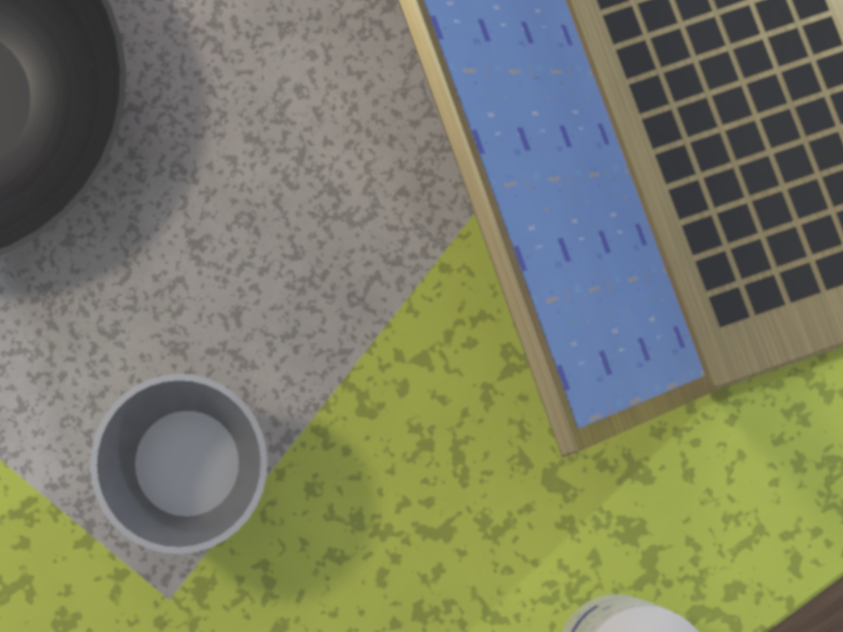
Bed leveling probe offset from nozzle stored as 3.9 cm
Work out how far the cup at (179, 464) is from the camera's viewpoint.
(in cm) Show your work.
Actual size ≈ 8.1 cm
Opposite edges: (115, 526), (240, 401)
Size in the image = sqrt((240 - 115)^2 + (526 - 401)^2) = 177 px
Focal length ≈ 2090 px
Distance = focal length * actual size / size in the image = 2090 * 8.1 / 177 = 95.6 cm
